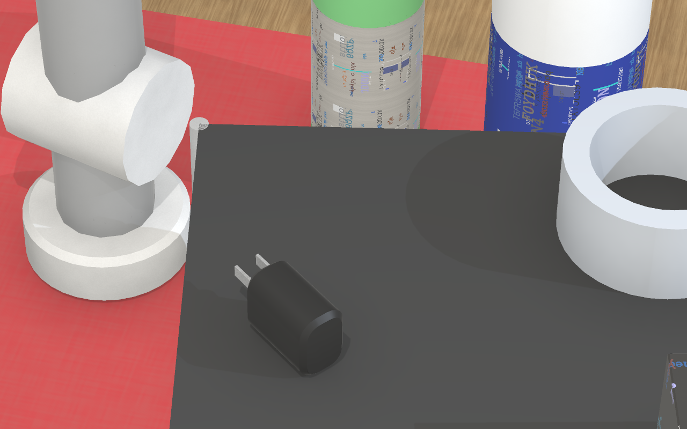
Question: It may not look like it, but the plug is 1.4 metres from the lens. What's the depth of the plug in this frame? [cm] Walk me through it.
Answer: Depth ≈ 140.0 cm (as stated)
No estimate is needed, so the answer is 140.0 cm.
